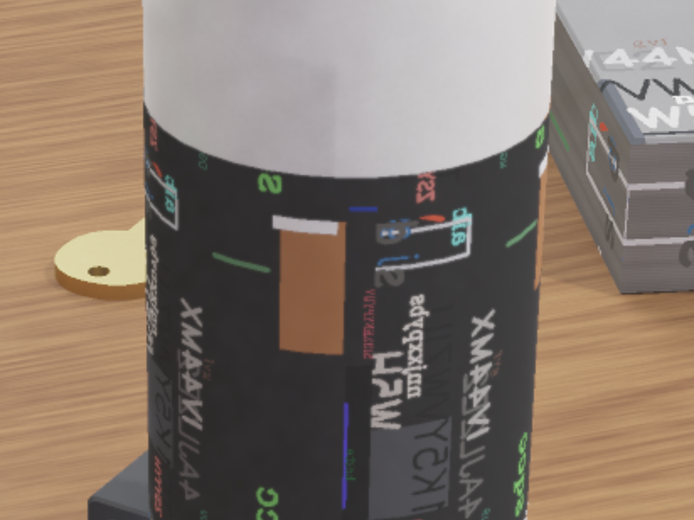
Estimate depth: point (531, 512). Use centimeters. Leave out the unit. 42.9
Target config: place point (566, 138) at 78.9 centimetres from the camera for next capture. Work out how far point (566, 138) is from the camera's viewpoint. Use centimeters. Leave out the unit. 52.8
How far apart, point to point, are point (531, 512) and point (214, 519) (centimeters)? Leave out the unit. 8.6
